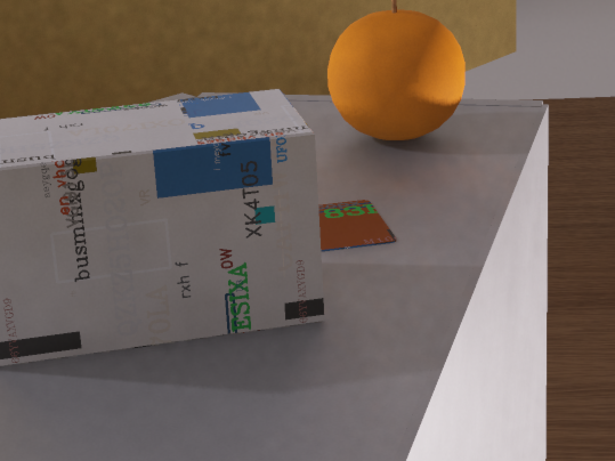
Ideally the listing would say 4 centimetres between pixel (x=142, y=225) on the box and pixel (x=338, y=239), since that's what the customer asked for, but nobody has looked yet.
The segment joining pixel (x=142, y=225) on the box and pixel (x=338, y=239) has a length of 13 centimetres.
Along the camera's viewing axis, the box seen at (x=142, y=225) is 50 centimetres out.
